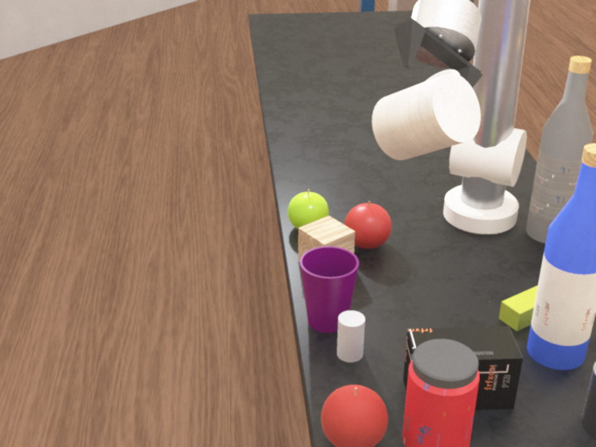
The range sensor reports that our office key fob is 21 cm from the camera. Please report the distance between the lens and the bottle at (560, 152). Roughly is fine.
approx. 129 cm

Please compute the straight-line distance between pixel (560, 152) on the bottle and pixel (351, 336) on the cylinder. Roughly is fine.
approx. 47 cm

